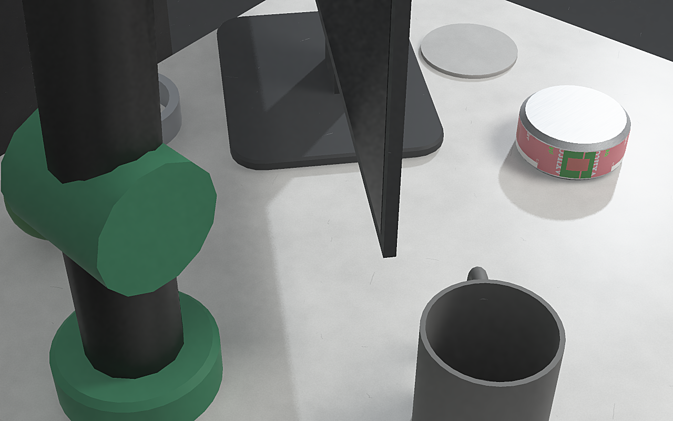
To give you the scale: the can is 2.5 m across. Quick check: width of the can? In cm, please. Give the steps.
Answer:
2.5 m can't be right, so I'll go by the picture.
Distance ≈ 80.2 cm
Edges: (517, 124), (627, 141)
Apparent size = √((627 - 517)² + (141 - 124)²) = 111 px
Focal length ≈ 1050 px
True size = distance · apparent size / focal length = 80.2 · 111 / 1050 = 8.5 cm
